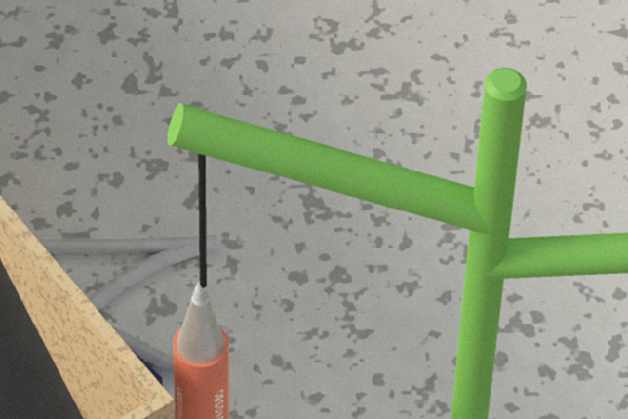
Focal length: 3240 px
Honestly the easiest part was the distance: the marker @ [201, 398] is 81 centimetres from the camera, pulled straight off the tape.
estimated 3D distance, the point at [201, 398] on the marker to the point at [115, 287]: 20 centimetres
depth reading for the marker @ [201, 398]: 81 centimetres
